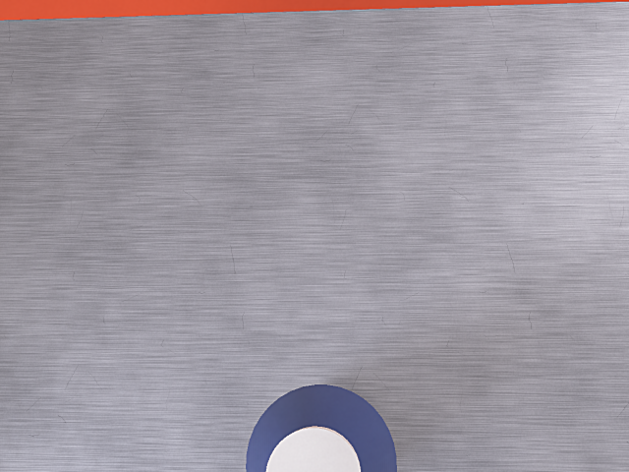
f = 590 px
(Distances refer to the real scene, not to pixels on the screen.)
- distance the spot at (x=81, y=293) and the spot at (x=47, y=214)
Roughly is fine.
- 6 centimeters
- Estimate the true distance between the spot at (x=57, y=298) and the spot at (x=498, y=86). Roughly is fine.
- 32 centimeters
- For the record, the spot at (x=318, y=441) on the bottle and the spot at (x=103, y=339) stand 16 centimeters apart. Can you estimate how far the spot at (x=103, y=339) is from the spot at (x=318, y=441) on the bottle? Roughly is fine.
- 16 centimeters
